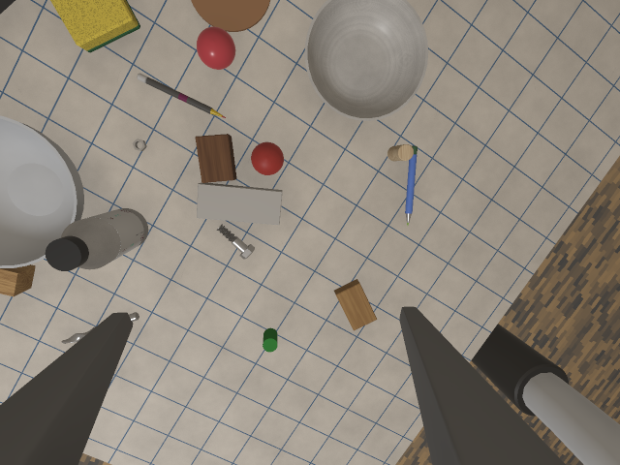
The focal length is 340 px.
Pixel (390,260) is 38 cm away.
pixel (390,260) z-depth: 38 cm
